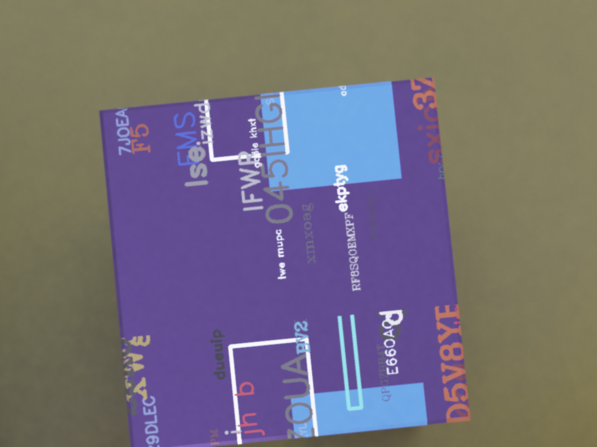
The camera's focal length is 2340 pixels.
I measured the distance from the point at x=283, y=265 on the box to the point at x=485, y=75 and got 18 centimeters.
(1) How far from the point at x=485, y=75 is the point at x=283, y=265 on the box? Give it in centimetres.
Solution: 18
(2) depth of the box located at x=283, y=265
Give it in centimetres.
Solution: 42.6
